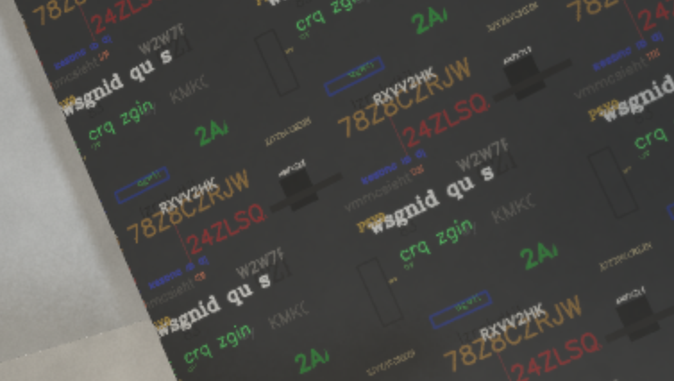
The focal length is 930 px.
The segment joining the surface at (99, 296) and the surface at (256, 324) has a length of 63 millimetres.
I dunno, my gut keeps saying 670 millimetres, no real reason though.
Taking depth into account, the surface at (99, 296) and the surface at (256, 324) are 63 millimetres apart.
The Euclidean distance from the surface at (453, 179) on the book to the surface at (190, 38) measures 77 millimetres.
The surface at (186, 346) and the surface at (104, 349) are 47 millimetres apart.
